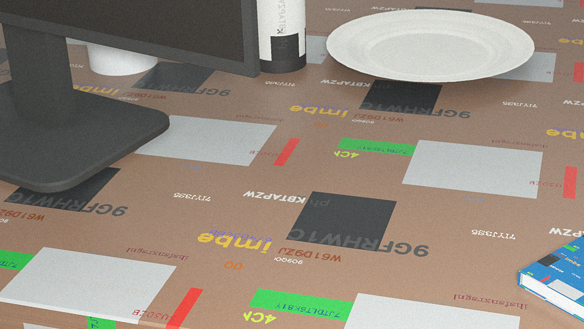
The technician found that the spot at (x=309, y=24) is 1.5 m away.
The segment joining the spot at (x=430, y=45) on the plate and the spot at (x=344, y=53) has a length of 0.141 m.
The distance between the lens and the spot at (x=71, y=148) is 1.104 m.
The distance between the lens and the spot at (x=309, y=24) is 1.5 m.
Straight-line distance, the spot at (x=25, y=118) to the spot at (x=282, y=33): 0.362 m.
